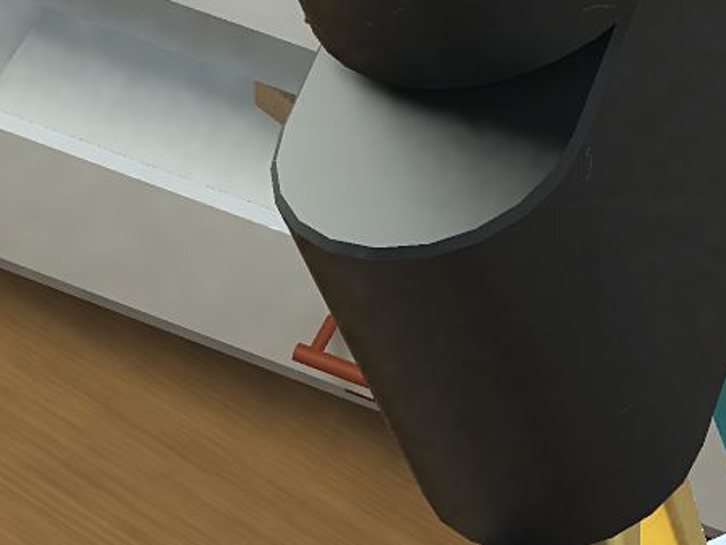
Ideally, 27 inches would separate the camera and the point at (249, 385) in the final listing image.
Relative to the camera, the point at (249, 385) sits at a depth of 78 inches.
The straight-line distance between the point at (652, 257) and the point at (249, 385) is 63 inches.
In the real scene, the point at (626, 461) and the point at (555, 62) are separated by 2 inches, point to point.
